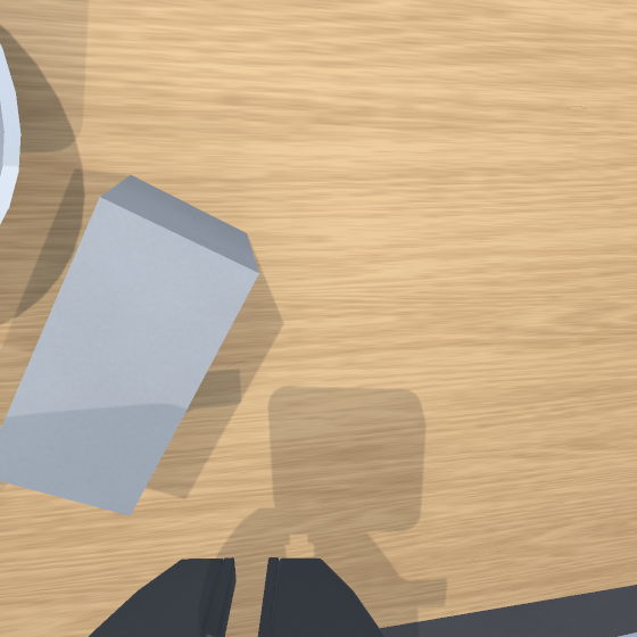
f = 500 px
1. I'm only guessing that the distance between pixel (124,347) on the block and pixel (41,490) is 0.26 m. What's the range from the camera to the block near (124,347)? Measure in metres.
Approximately 0.105 m.
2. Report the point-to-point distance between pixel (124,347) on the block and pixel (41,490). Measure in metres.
Close to 0.041 m.
